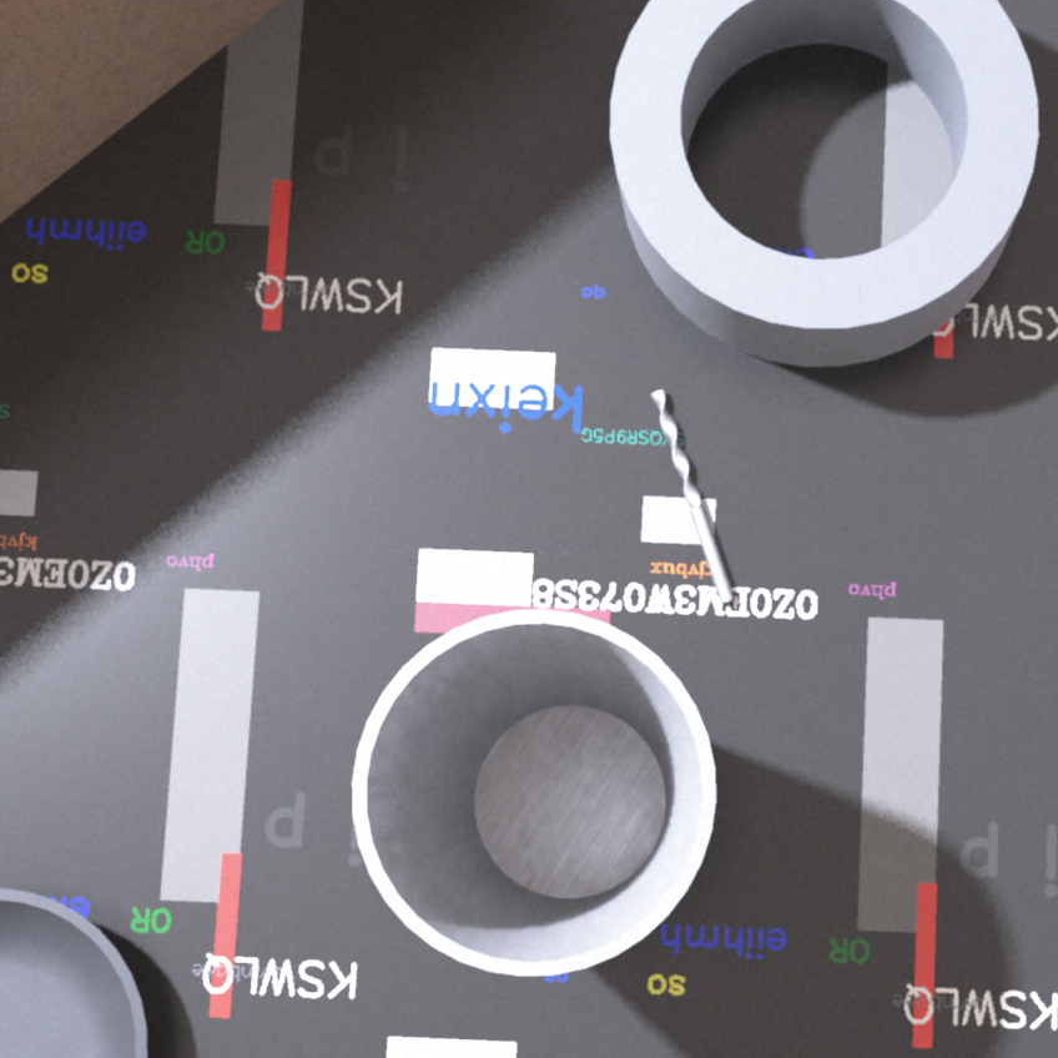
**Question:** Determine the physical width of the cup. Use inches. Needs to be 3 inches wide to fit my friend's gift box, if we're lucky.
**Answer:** It's about 3.2 inches across.

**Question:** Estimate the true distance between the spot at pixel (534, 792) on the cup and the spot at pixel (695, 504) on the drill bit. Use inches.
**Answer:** roughly 3.5 inches

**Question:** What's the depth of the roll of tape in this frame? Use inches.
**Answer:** 25.2 inches from the camera.

